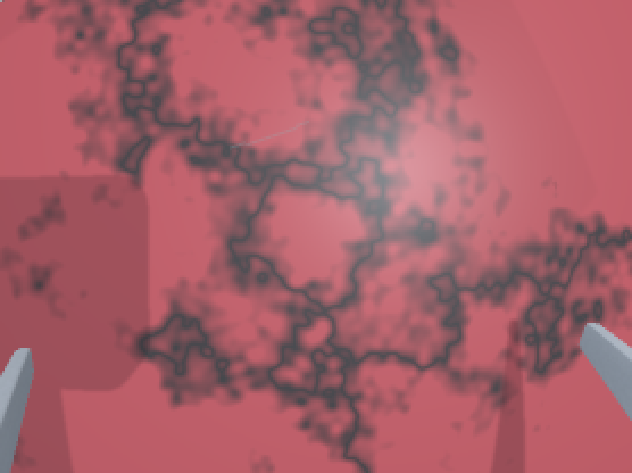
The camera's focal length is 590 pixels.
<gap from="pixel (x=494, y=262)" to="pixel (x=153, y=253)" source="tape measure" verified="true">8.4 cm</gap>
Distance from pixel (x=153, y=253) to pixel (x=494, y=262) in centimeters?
8.4 cm
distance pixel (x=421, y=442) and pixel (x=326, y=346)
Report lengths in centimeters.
3.7 cm
